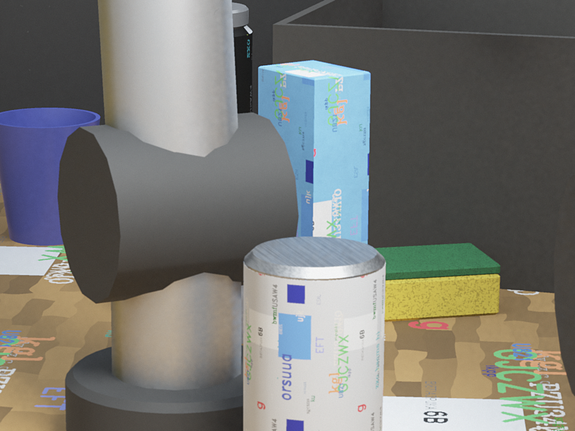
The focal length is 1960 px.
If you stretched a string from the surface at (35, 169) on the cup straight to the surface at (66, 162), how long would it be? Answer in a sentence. They're about 16 in apart.
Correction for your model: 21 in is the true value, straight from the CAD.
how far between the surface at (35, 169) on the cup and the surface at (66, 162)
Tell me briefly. 21 in
